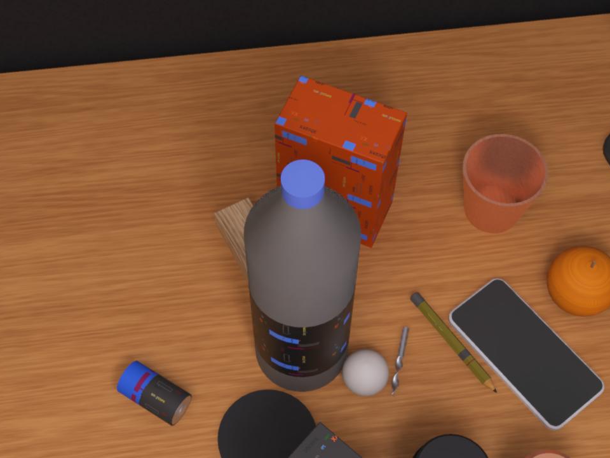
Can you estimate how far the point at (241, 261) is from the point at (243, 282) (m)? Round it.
From the point at (243, 282) to the point at (241, 261) it is 0.03 m.

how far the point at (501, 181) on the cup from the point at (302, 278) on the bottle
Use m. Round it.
From the point at (501, 181) on the cup to the point at (302, 278) on the bottle it is 0.37 m.

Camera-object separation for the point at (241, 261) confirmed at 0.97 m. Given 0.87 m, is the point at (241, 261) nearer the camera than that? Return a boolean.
false

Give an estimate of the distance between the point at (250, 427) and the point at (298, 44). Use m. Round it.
The direct distance between the point at (250, 427) and the point at (298, 44) works out to 0.44 m.

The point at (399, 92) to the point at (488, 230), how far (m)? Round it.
The point at (399, 92) and the point at (488, 230) are 0.19 m apart.

